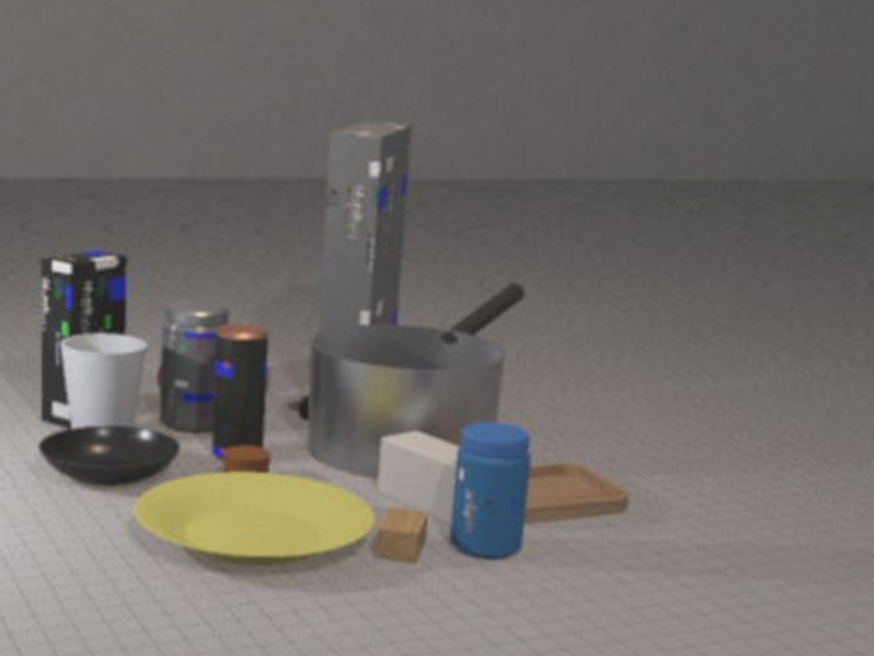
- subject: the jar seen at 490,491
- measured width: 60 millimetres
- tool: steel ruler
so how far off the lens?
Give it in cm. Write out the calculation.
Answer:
Real size ≈ 6.0 cm (your figure)
Edges: (455, 488), (527, 494)
Apparent size = √((527 - 455)² + (494 - 488)²) = 72 px
Focal length ≈ 1390 px
Depth = focal length · real size / apparent size = 1390 · 6.0 / 72 = 115.8 cm
